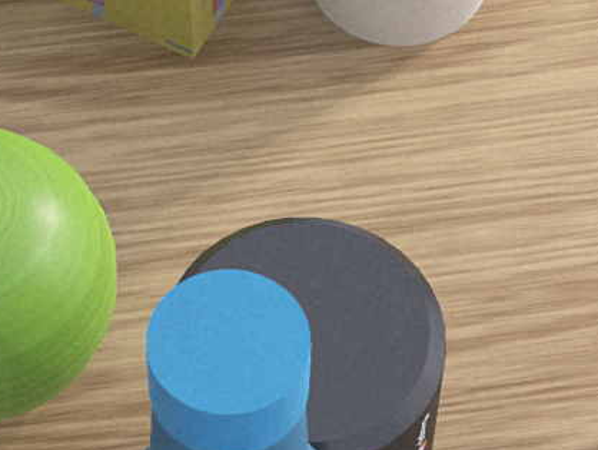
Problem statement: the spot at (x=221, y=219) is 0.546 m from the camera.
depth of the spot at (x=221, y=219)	0.546 m
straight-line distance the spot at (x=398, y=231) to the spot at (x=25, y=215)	0.095 m
